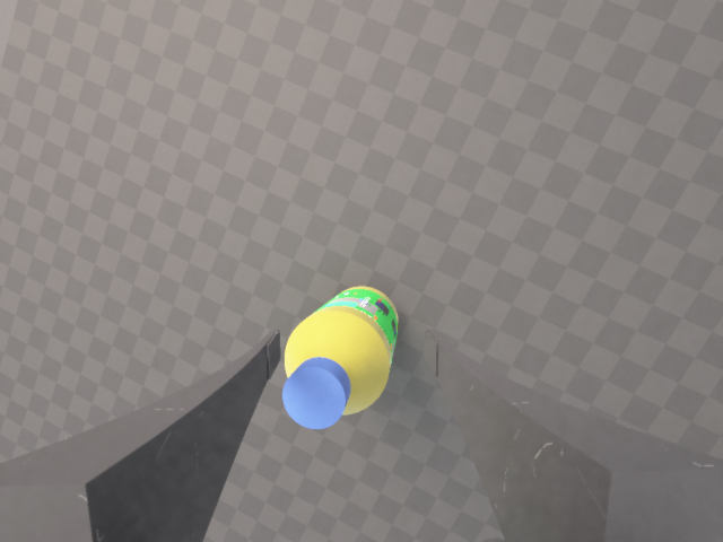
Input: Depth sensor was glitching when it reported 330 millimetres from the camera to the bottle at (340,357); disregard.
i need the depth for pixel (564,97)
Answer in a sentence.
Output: Pixel (564,97) has a depth from the camera of 259 millimetres.
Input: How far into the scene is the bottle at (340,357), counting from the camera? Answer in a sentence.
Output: The camera sees the bottle at (340,357) at a depth of 176 millimetres.
